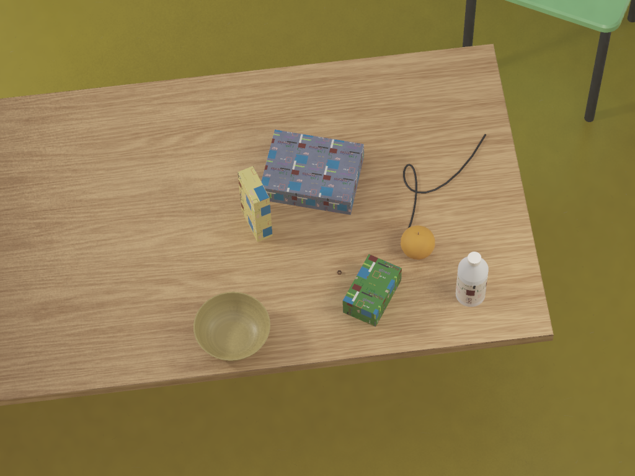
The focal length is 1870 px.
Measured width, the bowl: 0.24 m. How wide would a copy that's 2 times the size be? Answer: 0.48 m
